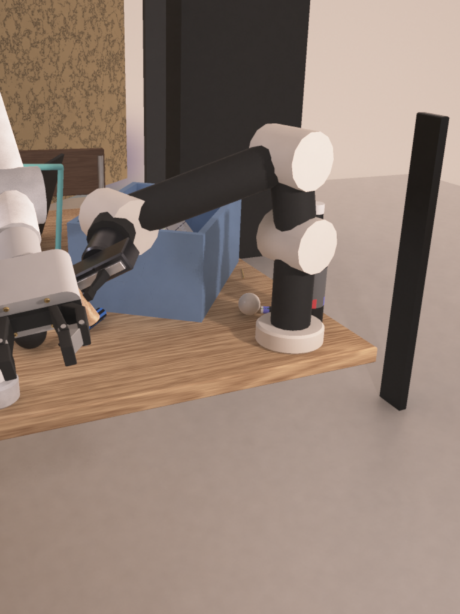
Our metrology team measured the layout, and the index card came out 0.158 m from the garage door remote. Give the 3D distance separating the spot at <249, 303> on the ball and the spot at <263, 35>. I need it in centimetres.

310.2 cm

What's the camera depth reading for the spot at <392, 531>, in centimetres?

210.4 cm

